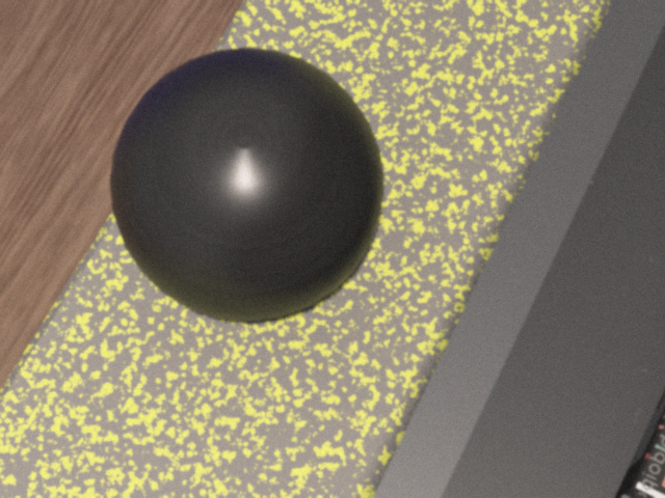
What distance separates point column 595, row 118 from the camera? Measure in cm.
28.9
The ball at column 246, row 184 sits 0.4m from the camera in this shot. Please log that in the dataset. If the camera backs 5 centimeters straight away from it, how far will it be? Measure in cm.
45
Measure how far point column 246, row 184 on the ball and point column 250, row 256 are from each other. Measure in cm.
1.6
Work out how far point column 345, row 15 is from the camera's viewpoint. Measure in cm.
47.3
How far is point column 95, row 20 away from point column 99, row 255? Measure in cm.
99.3
